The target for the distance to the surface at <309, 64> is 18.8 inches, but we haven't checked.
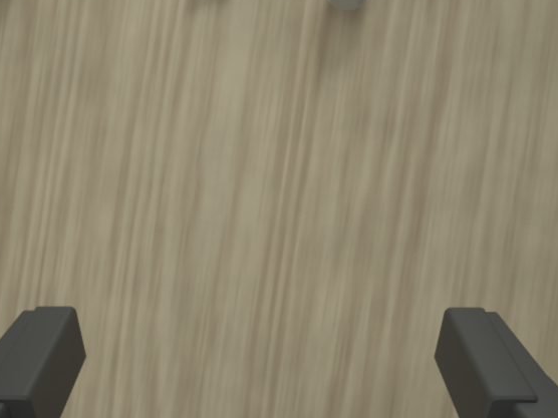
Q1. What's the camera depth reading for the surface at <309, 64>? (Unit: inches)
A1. 13.4

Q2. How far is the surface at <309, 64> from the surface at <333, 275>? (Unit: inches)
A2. 5.6

